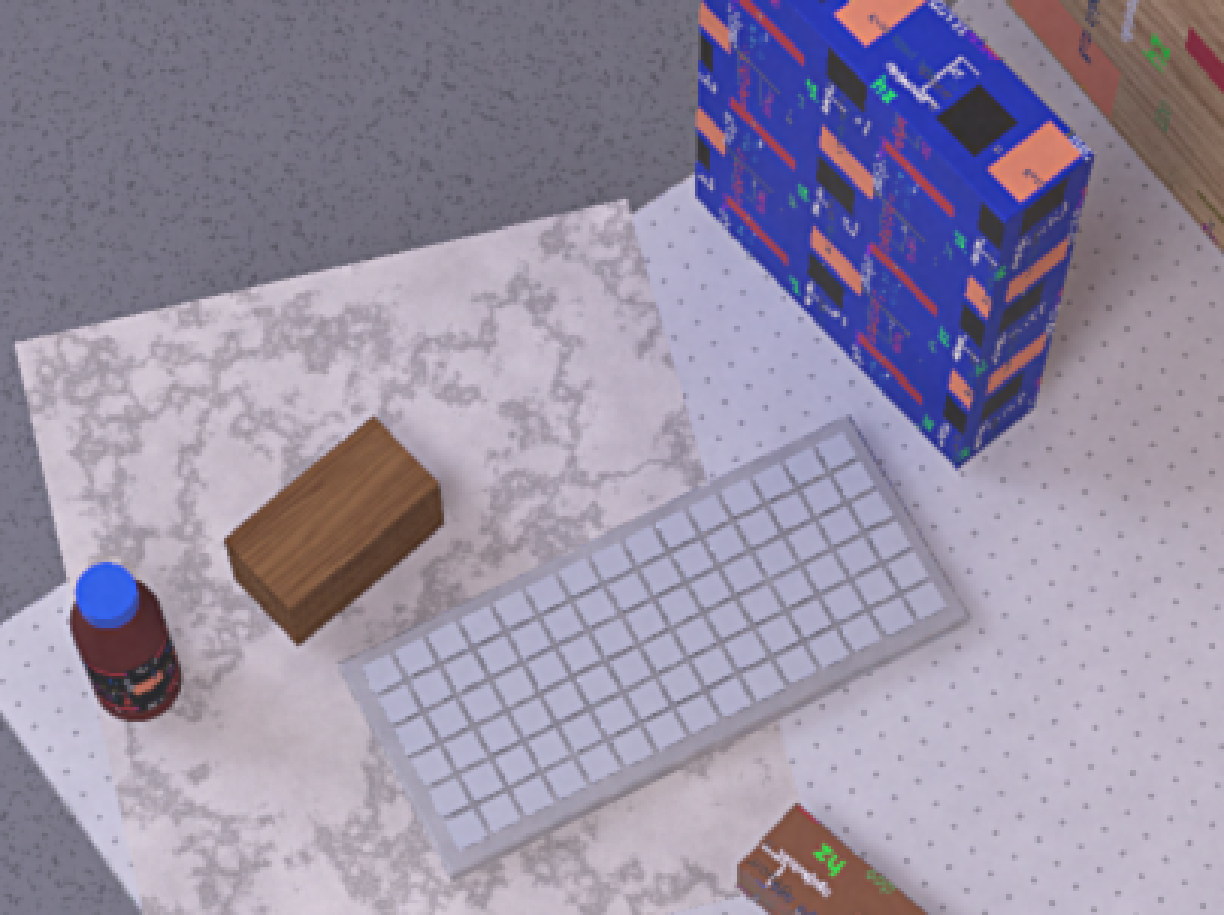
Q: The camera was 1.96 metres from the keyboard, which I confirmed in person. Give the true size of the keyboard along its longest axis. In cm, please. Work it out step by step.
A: Depth = 196.0 cm (given)
Edges: (394, 773), (907, 516)
Size in the image = sqrt((907 - 394)**2 + (773 - 516)**2) = 574 px
Focal length ~ 3800 px
Actual size = depth * size in the image / focal length = 196.0 * 574 / 3800 = 29.6 cm
